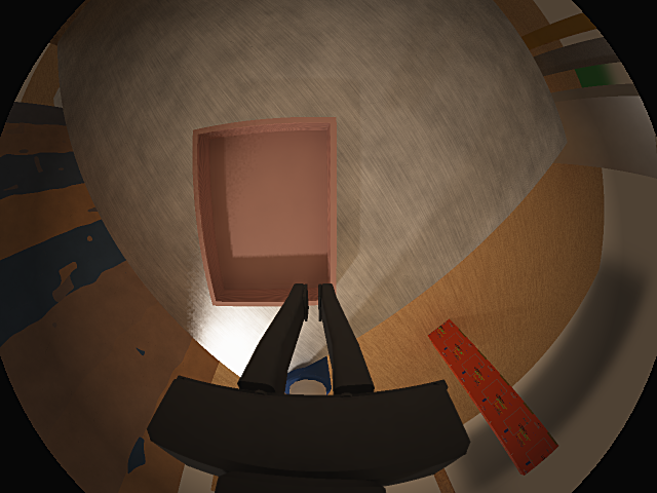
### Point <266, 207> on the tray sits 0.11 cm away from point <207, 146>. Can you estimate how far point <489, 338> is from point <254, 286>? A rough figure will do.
2.32 m

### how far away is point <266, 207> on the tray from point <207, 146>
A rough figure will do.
About 0.11 m, going by the photo. Is 0.11 cm a typo?

